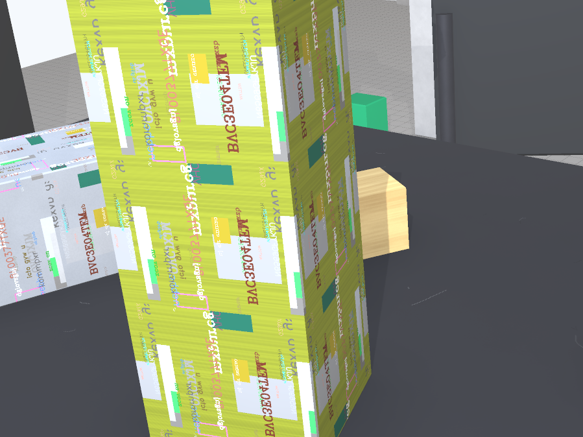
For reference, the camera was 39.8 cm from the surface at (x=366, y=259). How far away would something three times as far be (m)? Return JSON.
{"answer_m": 1.194}
